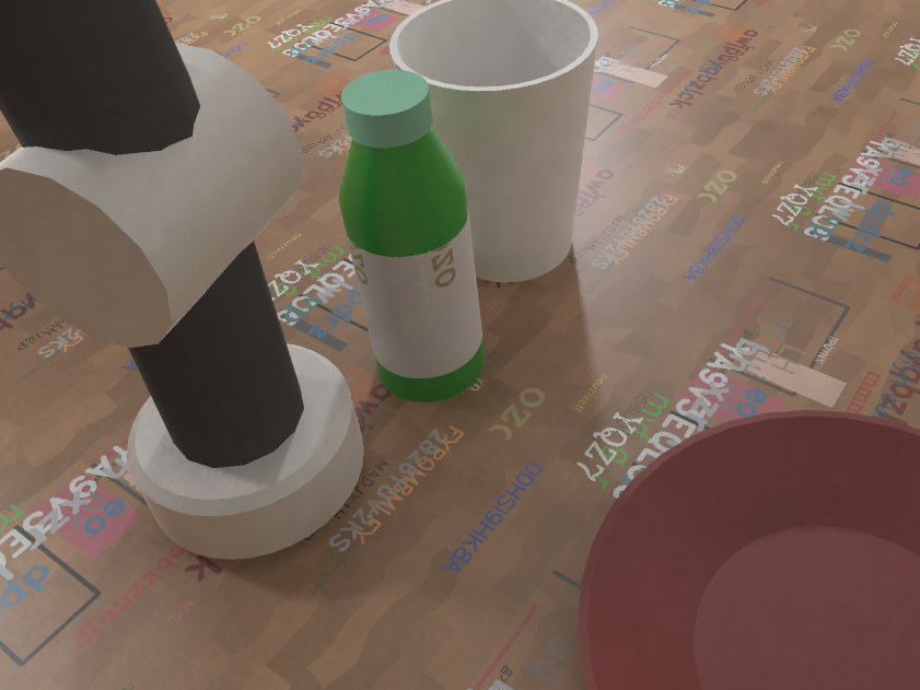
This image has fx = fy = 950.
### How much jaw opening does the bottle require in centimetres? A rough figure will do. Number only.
4

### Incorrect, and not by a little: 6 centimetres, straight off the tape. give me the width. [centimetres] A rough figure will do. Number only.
6

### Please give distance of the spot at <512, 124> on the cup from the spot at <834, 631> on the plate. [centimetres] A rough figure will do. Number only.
29

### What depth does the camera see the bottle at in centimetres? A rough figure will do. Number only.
45

